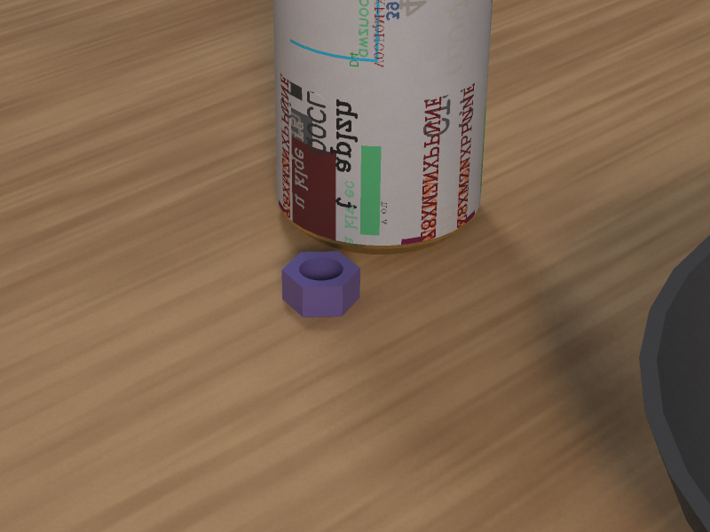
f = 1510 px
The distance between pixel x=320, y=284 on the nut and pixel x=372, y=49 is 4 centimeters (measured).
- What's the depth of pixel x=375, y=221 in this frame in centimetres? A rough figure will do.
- about 27 centimeters
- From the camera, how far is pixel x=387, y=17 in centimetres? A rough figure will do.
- about 25 centimeters
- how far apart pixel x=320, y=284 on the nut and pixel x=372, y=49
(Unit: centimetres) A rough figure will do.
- 4 centimeters
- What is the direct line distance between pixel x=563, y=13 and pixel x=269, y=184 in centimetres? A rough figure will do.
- about 11 centimeters
